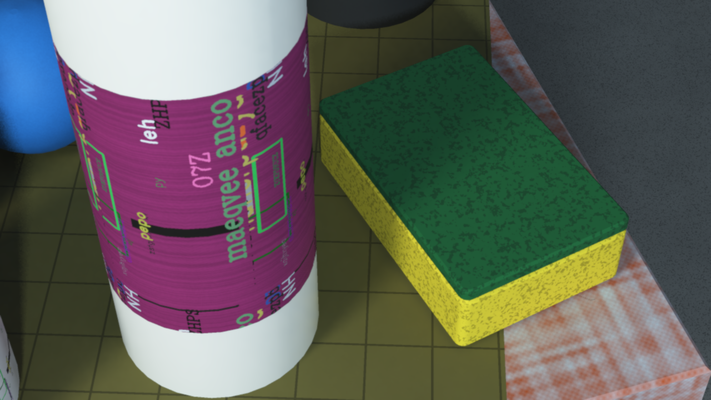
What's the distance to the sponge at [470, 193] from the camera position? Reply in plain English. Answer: The range from the camera to the sponge at [470, 193] is 49.1 centimeters.
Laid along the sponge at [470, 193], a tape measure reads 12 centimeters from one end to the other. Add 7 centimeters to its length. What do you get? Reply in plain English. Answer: That would be 19 centimeters.
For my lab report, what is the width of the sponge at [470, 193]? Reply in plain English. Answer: The true width of the sponge at [470, 193] is 8.1 centimeters.
